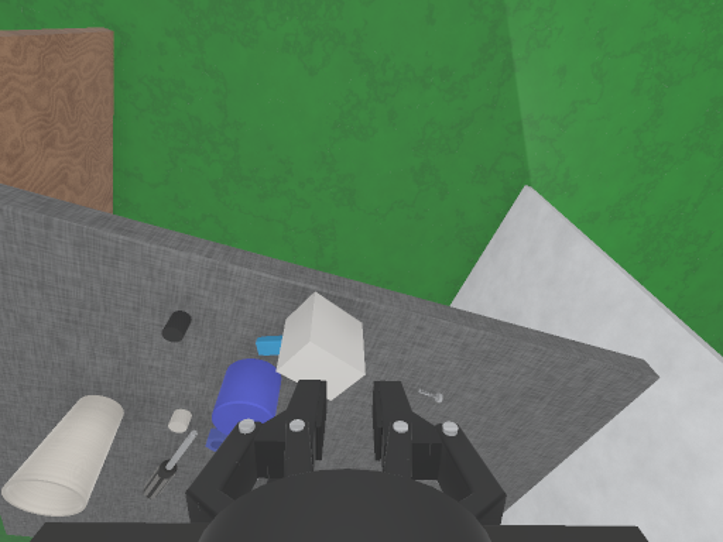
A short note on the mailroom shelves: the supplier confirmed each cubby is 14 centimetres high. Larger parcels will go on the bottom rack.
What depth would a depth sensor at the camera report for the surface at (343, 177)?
Looks like 97.9 centimetres.
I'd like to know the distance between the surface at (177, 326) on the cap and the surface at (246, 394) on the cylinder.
Around 8.4 centimetres.
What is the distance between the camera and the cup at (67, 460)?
The depth is 33.2 centimetres.
